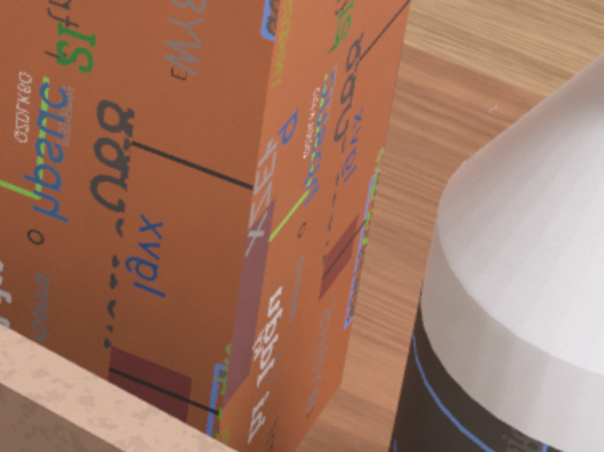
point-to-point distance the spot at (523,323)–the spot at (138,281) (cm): 10
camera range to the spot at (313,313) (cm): 48
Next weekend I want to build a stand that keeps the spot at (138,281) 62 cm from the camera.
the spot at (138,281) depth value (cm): 43
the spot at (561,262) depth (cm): 36
